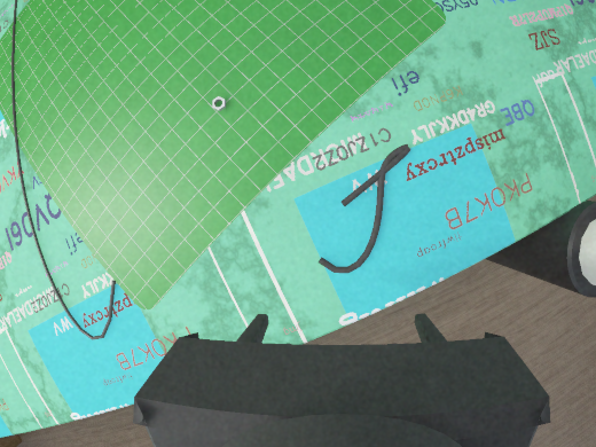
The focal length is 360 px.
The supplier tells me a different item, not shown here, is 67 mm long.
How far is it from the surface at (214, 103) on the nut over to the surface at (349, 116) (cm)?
Approx. 10.3 cm.
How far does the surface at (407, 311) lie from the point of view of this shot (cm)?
Approx. 99.3 cm.
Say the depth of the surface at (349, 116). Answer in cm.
Approx. 25.8 cm.
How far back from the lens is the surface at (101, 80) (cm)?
Approx. 26.6 cm.
